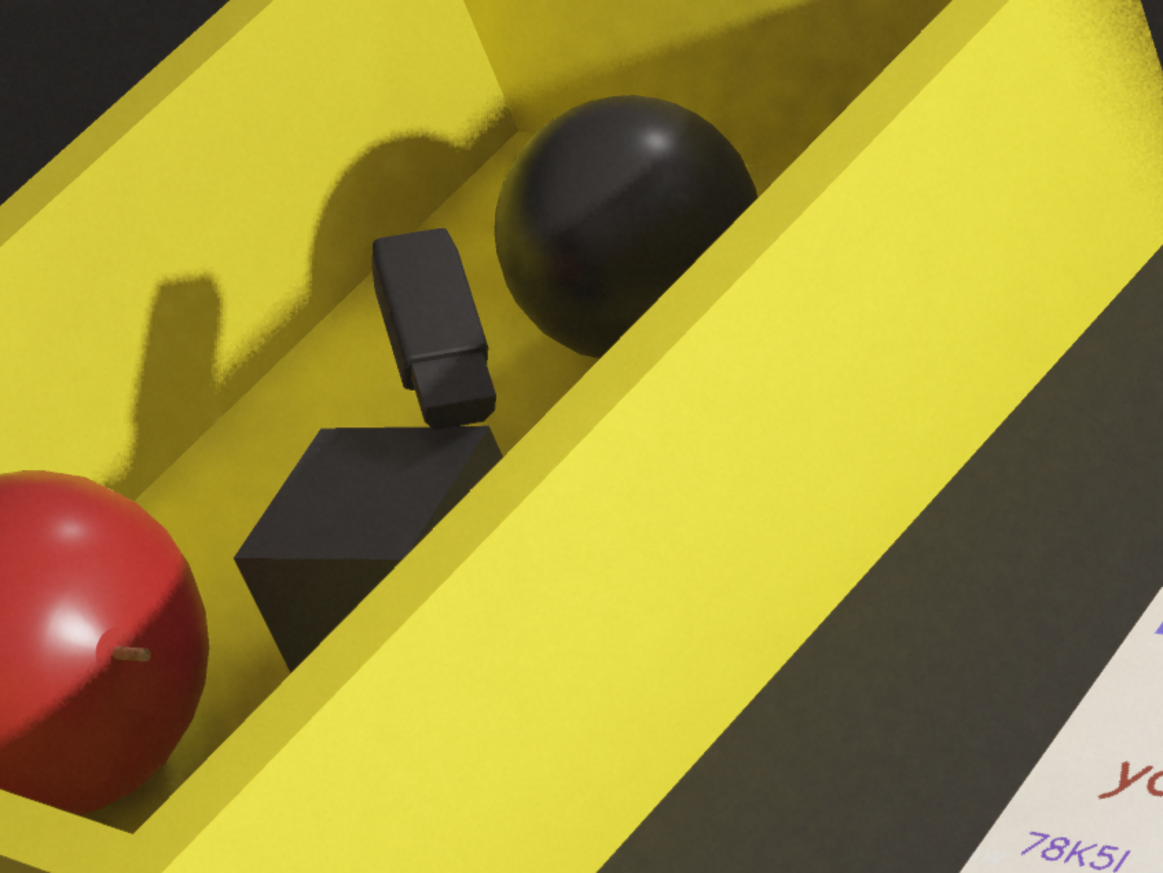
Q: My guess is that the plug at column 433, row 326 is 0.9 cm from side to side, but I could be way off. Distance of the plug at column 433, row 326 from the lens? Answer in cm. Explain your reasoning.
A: Physical span ≈ 1.9 cm
Opposite edges: (389, 342), (478, 315)
Apparent span = √((478 − 389)² + (342 − 315)²) = 93 px
Focal length ≈ 4210 px
Distance from the camera = focal length × physical span / apparent span = 4210 × 1.9 / 93 = 86.0 cm
